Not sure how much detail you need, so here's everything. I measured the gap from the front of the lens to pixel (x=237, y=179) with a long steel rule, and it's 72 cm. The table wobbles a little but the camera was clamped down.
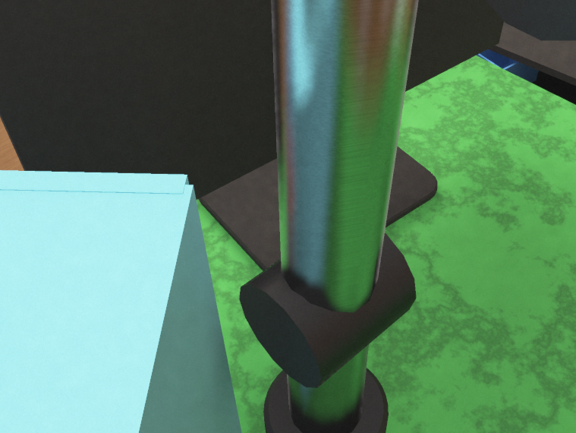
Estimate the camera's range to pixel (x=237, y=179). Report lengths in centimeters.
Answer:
72
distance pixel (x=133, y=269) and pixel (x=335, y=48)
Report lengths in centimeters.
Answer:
11.2
